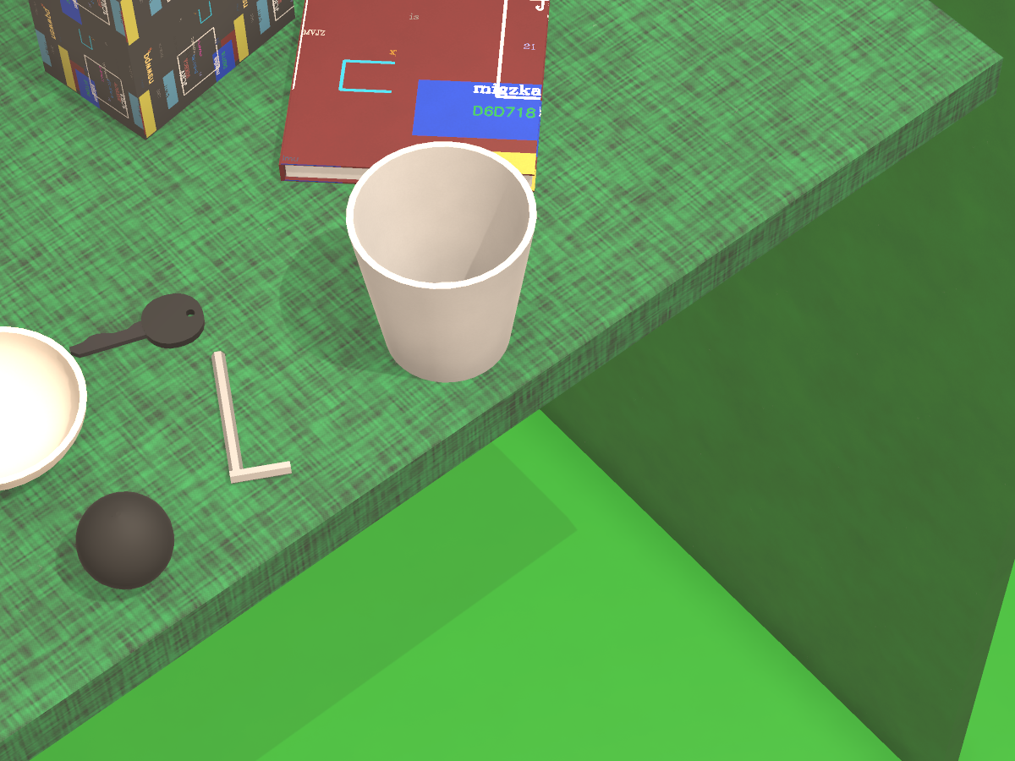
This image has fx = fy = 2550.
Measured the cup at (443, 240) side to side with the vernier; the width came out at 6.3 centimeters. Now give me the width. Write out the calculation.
Physical span ≈ 6.3 cm, as given
There's nothing to calculate: the width is 6.3 cm.
